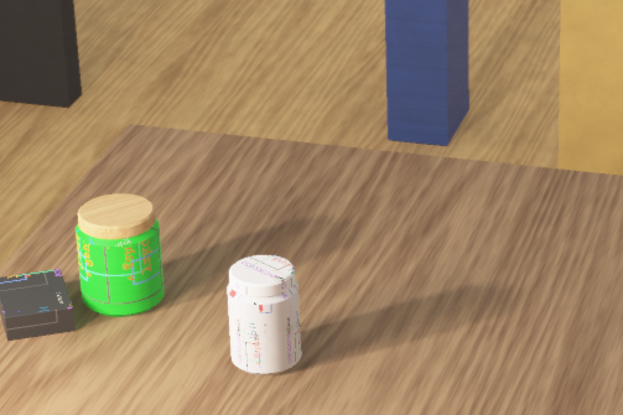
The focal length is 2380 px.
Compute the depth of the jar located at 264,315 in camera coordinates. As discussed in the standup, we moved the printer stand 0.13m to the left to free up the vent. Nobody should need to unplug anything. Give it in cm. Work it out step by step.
True size ≈ 6.7 cm
Edges: (230, 316), (299, 313)
Size in pixels = sqrt((299 - 230)^2 + (316 - 313)^2) = 69 px
Distance from the camera = focal length * true size / size in pixels = 2380 * 6.7 / 69 = 231.1 cm
